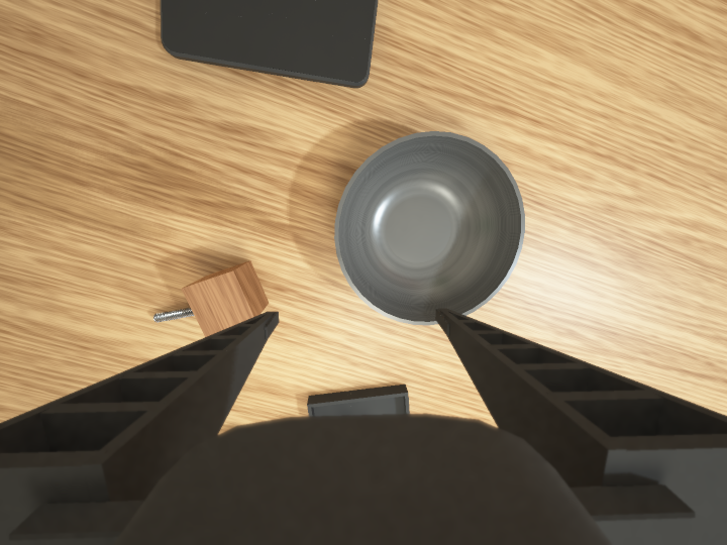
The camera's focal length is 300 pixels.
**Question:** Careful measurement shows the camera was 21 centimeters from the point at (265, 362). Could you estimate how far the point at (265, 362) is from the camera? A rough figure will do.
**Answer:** 21 centimeters

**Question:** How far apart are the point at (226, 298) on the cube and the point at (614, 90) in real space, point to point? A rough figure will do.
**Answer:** 26 centimeters

